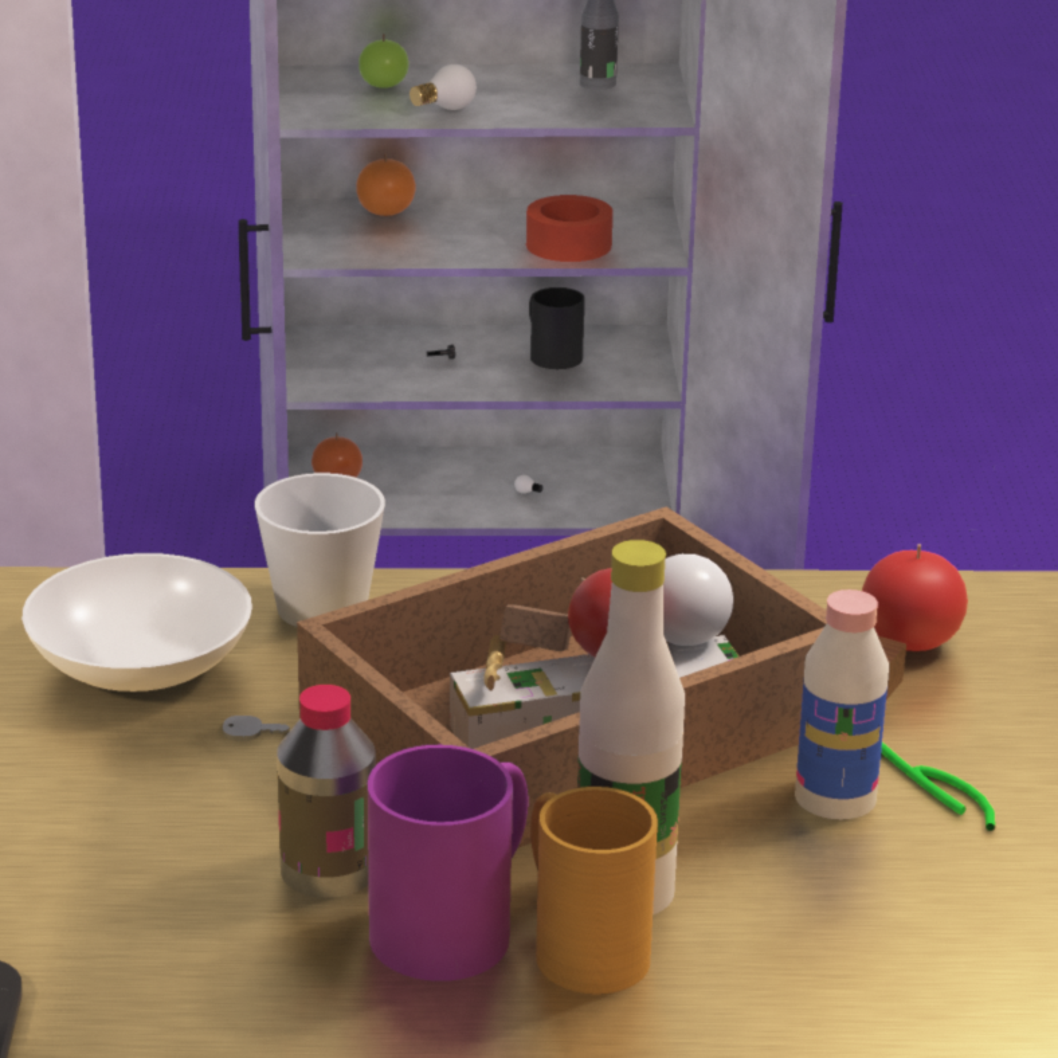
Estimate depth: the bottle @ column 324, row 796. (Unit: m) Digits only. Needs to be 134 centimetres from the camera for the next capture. 1.62
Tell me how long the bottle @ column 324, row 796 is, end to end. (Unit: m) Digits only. 0.13
